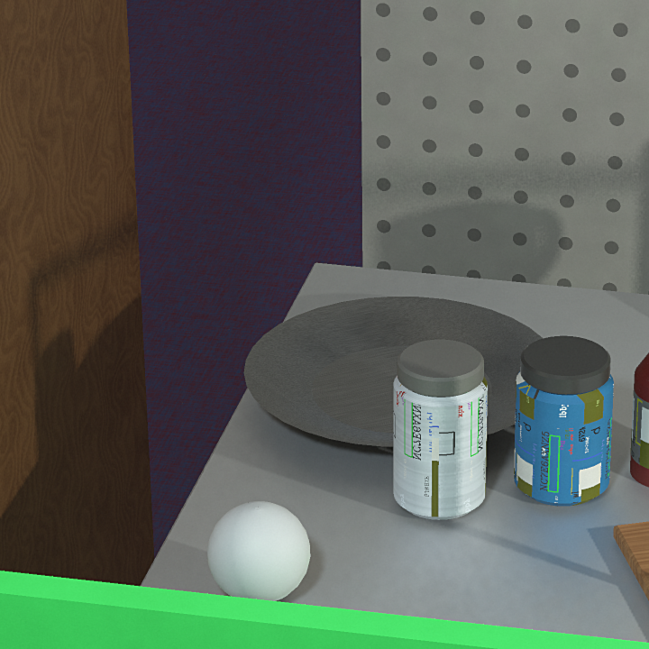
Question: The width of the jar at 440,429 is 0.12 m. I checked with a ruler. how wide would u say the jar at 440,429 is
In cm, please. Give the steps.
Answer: Physical size ≈ 12.0 cm (from the question)
No estimate is needed, so the answer is 12.0 cm.
